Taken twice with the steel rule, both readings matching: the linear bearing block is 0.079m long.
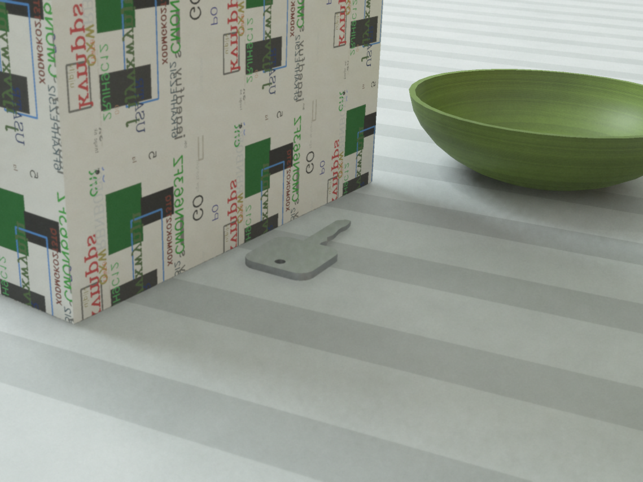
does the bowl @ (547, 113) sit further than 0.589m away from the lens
No
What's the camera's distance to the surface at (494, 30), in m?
0.849m
